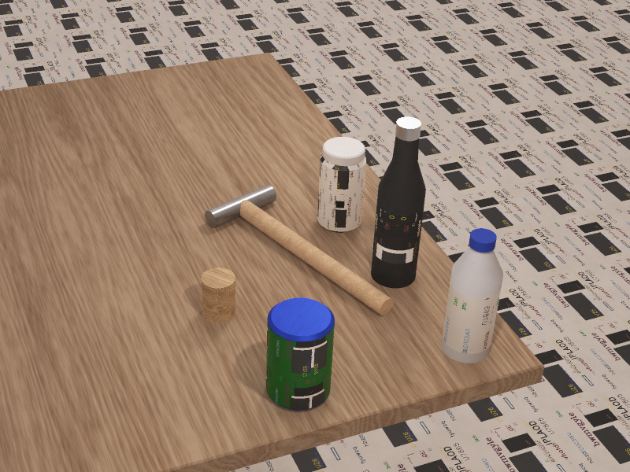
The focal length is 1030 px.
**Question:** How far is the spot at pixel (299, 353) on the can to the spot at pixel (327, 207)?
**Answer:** 36.5 centimeters

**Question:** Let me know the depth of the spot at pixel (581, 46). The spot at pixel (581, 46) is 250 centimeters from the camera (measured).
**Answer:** 250 centimeters

